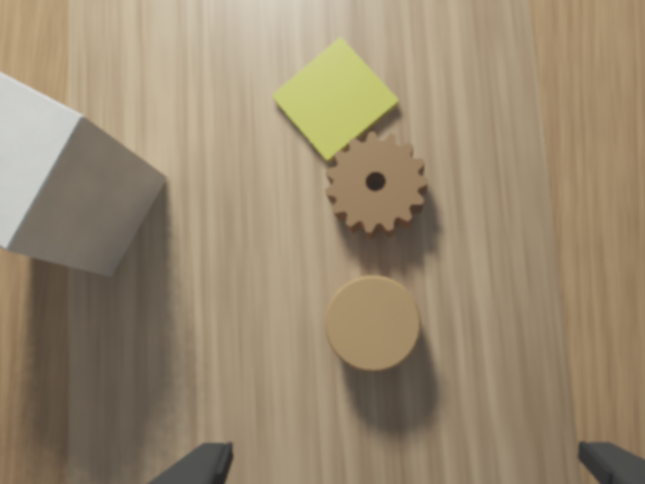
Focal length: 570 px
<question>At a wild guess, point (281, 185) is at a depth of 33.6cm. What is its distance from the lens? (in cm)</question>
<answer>approximately 30.3cm</answer>
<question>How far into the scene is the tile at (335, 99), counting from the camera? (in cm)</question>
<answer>approximately 30.1cm</answer>
